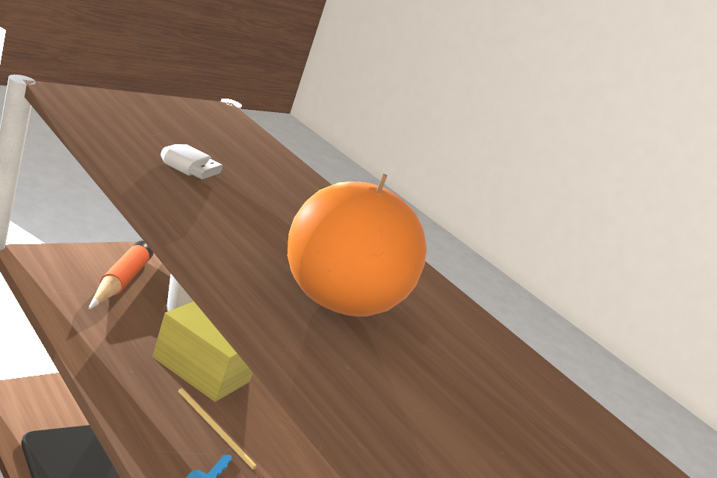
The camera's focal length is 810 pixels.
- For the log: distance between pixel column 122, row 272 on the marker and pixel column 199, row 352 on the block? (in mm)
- 121 mm.
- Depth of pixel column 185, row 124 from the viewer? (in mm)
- 630 mm.
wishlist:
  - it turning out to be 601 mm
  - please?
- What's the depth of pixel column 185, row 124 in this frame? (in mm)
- 630 mm.
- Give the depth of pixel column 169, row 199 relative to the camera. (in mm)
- 501 mm.
